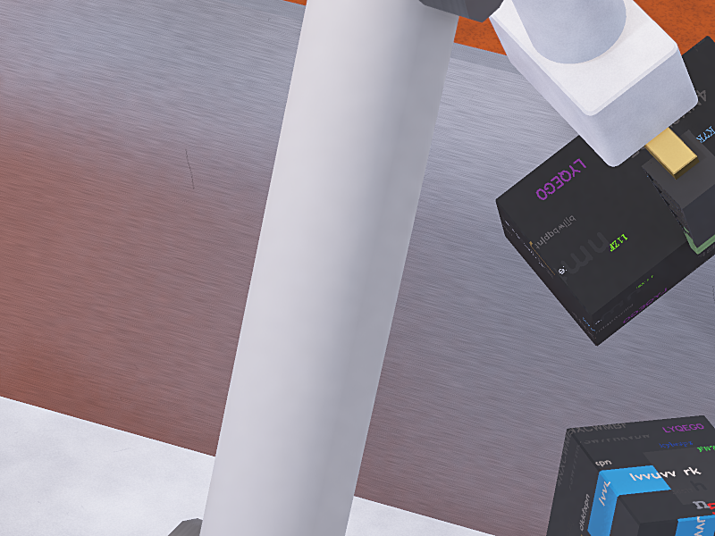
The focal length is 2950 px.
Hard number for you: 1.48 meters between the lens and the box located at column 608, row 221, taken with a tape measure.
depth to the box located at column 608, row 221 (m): 1.48
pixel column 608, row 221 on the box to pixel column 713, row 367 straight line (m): 0.19
